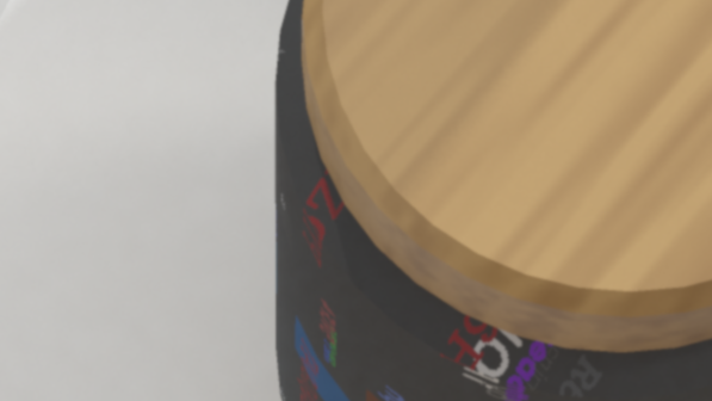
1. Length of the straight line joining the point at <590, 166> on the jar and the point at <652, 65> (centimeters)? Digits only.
1.3
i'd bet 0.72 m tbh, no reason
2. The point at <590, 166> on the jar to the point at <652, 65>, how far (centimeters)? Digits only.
1.3
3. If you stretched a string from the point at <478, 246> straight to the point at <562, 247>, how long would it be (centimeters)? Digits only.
0.8
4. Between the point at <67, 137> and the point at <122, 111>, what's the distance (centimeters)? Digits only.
0.8
